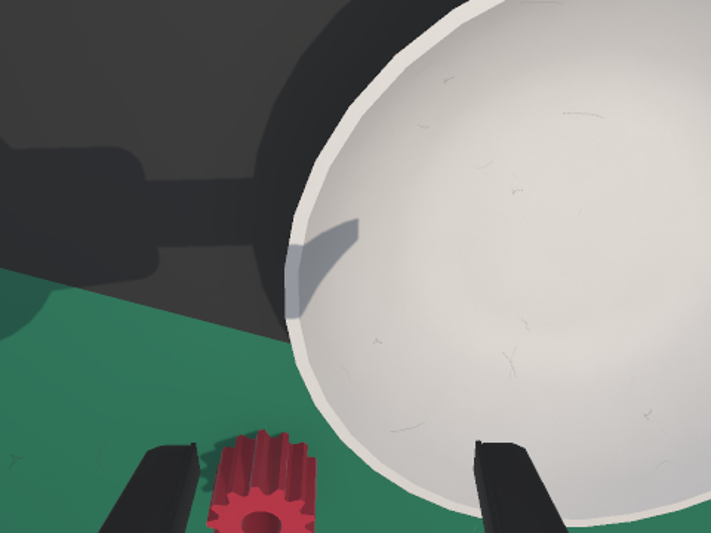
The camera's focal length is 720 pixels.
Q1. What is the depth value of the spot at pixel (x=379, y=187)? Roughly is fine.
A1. 0.17 m

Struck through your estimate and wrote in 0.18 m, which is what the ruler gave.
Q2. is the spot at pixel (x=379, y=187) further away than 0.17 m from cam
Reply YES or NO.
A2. YES

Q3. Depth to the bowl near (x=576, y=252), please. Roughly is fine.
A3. 0.2 m

